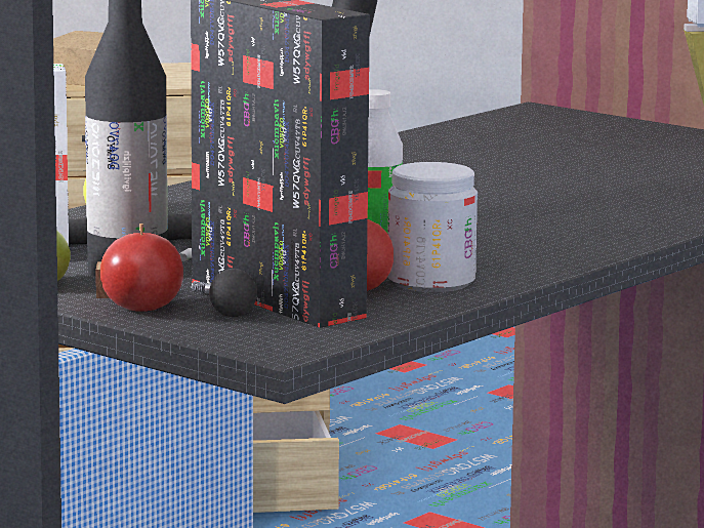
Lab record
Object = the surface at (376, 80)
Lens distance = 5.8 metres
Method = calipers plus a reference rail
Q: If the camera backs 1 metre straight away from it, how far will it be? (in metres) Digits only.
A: 6.8
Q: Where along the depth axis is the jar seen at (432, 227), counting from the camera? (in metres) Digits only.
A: 2.39
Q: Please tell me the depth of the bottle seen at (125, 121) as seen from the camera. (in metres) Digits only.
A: 2.41
